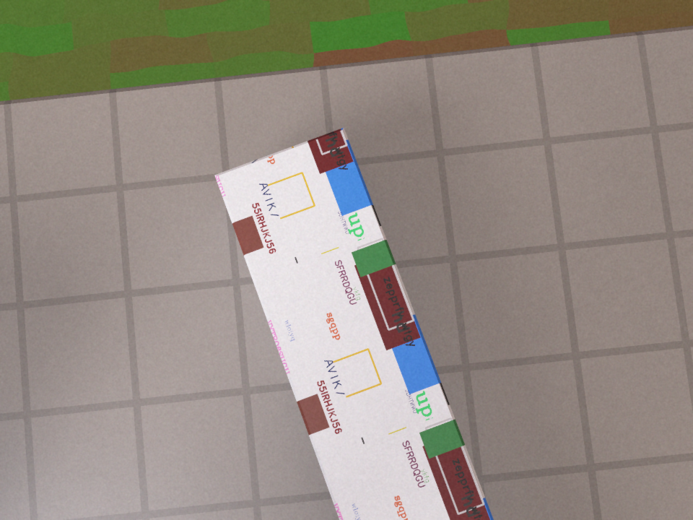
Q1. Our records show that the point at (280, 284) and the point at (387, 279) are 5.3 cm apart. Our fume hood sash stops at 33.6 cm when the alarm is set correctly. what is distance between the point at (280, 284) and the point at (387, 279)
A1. Straight line: 5.3 cm.

